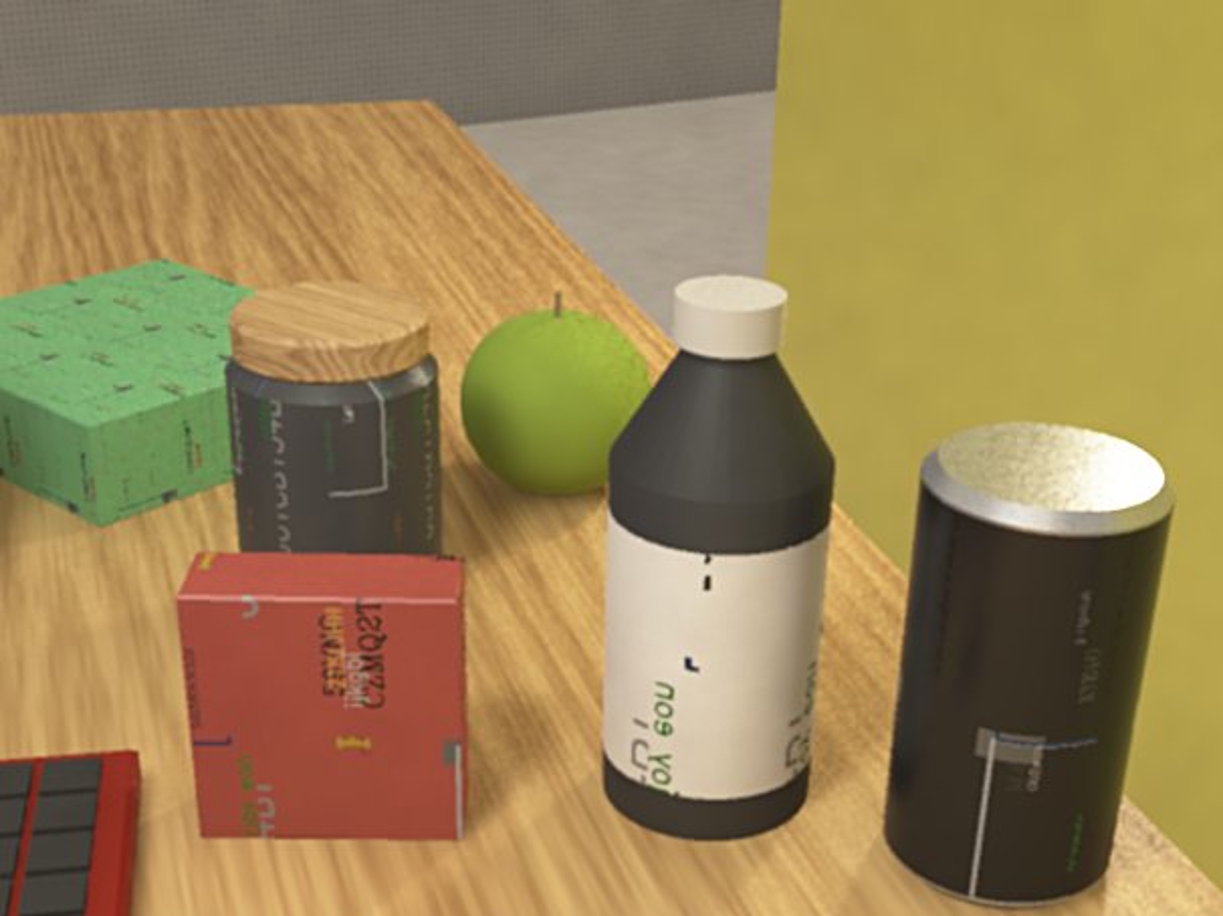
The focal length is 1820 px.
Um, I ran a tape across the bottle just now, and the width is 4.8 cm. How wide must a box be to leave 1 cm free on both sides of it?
6.8 cm.

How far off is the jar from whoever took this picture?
Roughly 46.1 cm.

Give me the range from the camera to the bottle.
Roughly 38.8 cm.

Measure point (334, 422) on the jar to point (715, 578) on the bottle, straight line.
Roughly 12.7 cm.

